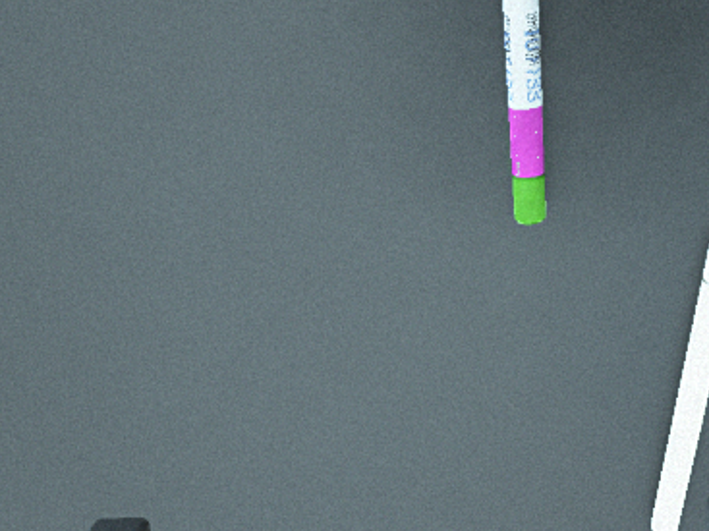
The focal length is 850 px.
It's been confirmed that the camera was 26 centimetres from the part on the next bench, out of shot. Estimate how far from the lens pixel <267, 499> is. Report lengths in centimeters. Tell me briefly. Roughly 31.6 centimetres from the viewpoint.
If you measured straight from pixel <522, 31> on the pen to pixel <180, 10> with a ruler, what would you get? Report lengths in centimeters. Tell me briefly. Close to 9.7 centimetres.
